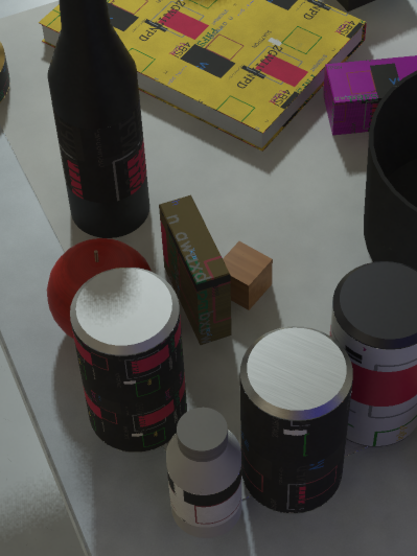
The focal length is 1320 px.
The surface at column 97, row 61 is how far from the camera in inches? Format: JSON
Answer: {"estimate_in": 34.1}
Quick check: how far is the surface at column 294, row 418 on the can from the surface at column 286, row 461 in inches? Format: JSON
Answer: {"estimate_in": 1.9}
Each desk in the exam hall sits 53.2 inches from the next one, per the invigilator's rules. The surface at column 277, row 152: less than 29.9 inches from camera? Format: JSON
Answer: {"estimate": false}
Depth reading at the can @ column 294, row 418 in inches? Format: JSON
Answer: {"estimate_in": 29.5}
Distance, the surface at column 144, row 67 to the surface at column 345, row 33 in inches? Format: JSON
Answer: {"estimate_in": 6.6}
